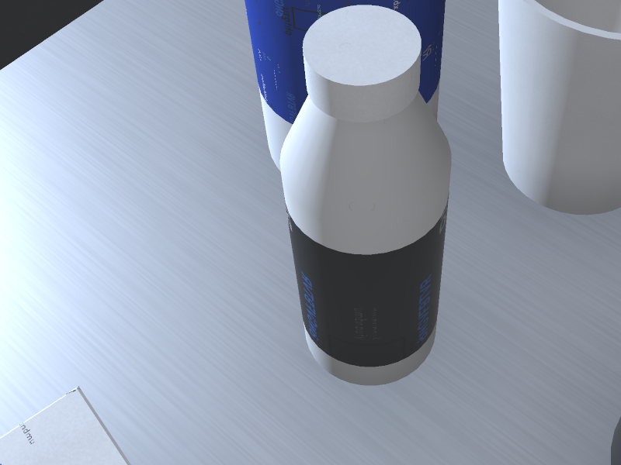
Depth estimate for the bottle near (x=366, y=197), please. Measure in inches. 9.3
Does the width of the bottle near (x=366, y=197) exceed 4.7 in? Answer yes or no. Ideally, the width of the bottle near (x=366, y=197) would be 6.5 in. No.
